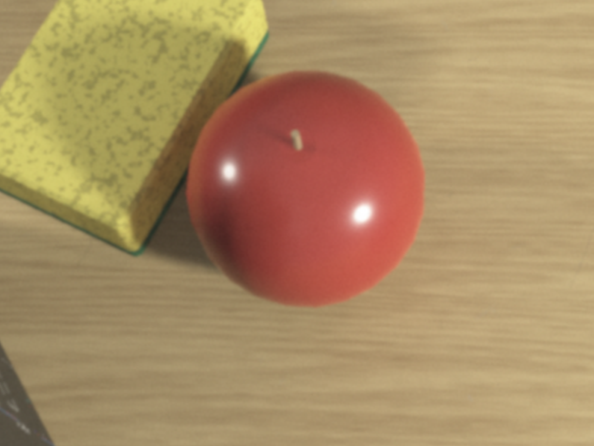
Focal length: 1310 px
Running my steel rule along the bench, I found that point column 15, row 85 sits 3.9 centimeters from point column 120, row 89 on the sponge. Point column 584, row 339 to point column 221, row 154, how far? Approx. 15 centimeters.
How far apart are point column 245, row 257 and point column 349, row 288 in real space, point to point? Approx. 3.7 centimeters.
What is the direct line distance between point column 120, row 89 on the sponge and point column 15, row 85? 3.9 centimeters.
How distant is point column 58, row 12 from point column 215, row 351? Approx. 14 centimeters.
